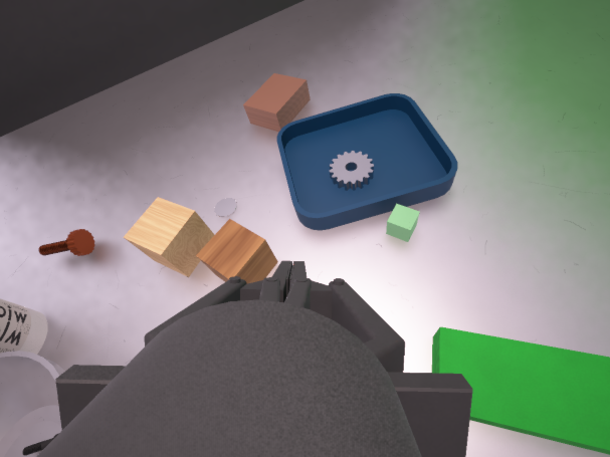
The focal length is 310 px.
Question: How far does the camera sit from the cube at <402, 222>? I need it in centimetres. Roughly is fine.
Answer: Roughly 23 cm.

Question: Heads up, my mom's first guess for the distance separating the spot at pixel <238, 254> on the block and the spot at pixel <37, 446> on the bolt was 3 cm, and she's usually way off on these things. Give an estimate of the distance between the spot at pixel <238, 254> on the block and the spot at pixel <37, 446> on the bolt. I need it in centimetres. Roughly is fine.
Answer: Roughly 17 cm.

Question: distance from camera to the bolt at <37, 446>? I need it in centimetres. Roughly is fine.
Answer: Roughly 20 cm.

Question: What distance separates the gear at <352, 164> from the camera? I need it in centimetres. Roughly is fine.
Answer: Roughly 28 cm.

